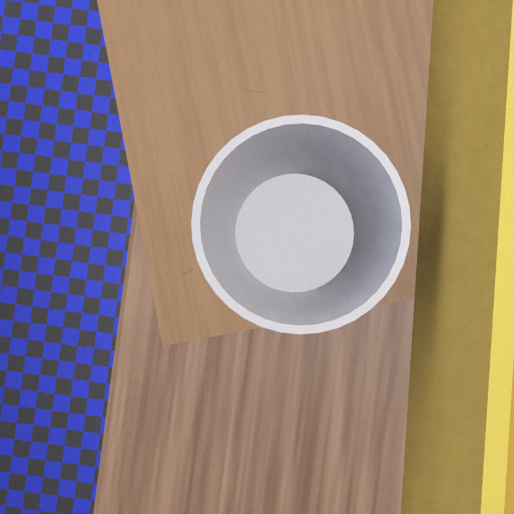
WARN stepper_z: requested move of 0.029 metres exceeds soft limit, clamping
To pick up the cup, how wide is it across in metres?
0.077 metres.
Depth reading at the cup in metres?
0.666 metres.
